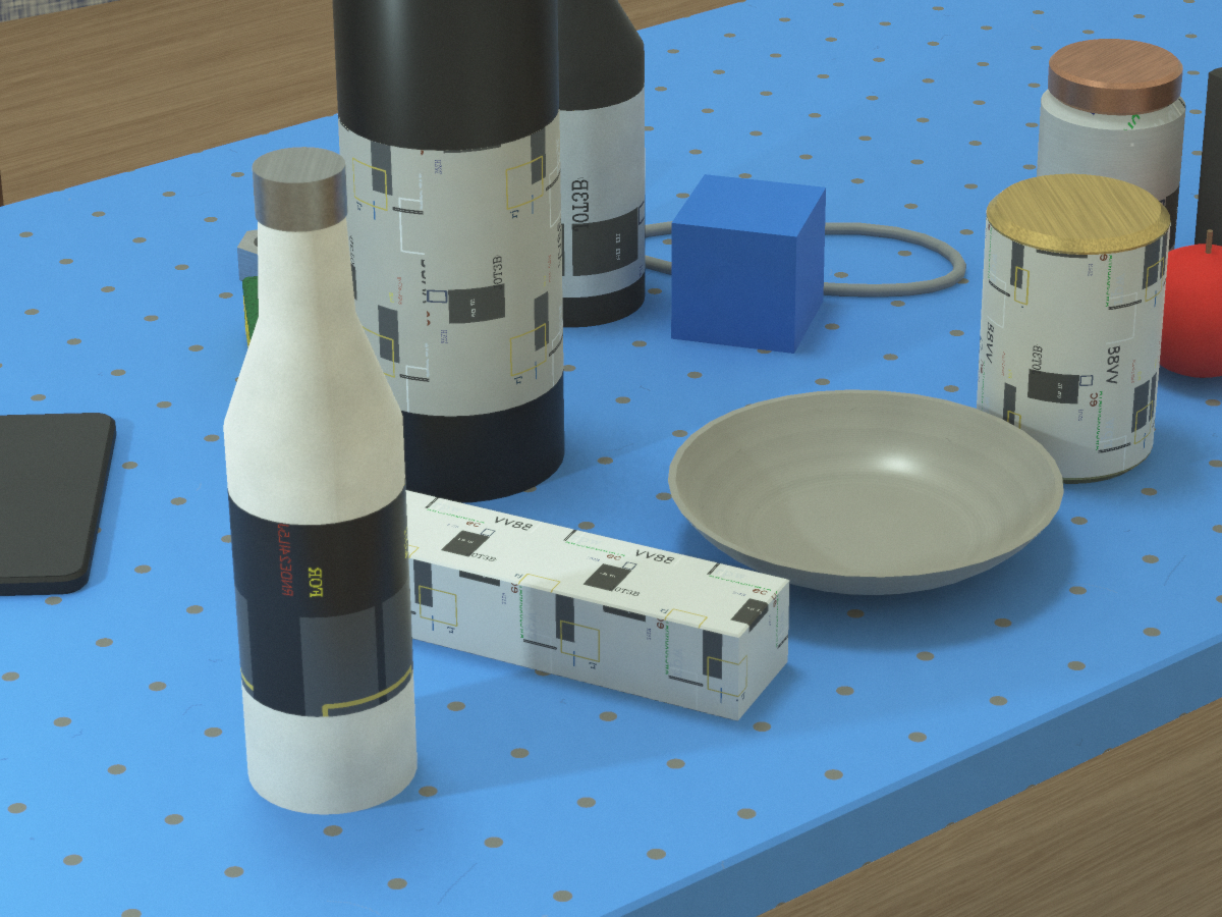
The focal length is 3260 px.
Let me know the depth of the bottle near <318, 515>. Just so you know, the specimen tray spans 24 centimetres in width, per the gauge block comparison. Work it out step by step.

Physical size ≈ 5.9 cm
Opposite edges: (228, 486), (405, 474)
Size in pixels = sqrt((405 - 228)^2 + (486 - 474)^2) = 177 px
Distance from the camera = focal length * physical size / size in pixels = 3260 * 5.9 / 177 = 108.7 cm
